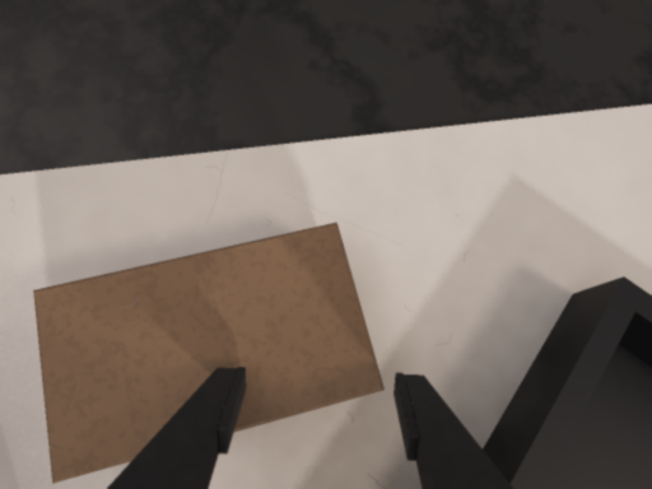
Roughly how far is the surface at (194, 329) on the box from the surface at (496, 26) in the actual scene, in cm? 15.8 centimetres
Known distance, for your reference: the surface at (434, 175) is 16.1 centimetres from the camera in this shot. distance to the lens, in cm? 16.1 centimetres
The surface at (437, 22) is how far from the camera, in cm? 18.2 centimetres
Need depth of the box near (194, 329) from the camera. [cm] 11.2 centimetres
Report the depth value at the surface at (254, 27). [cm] 17.4 centimetres
